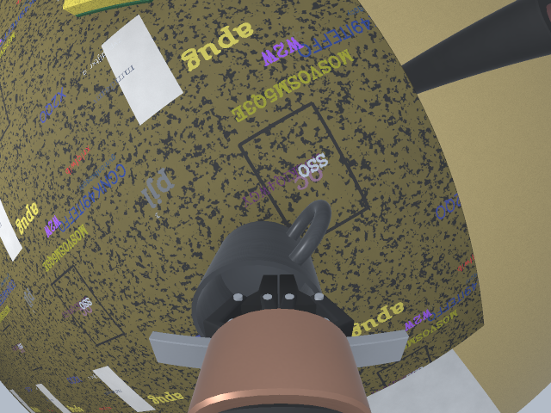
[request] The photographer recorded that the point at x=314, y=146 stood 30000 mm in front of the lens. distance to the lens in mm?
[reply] I think there's been a mix-up: it looks like 196 mm, not 30000 mm.
